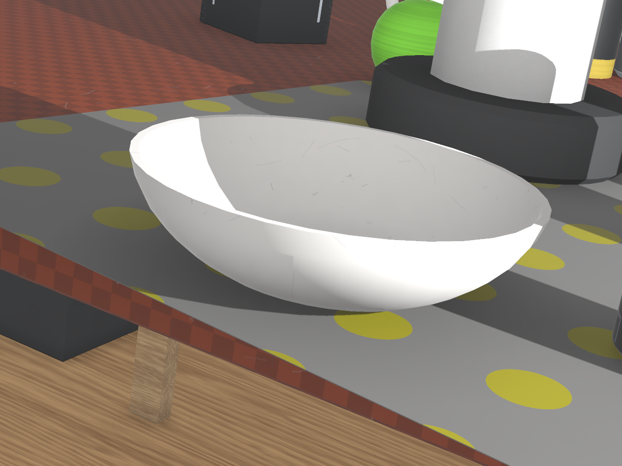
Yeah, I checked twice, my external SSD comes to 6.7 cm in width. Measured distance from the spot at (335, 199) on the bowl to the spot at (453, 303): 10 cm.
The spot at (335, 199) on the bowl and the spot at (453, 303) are 10 cm apart.
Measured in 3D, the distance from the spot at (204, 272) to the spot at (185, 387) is 226 cm.
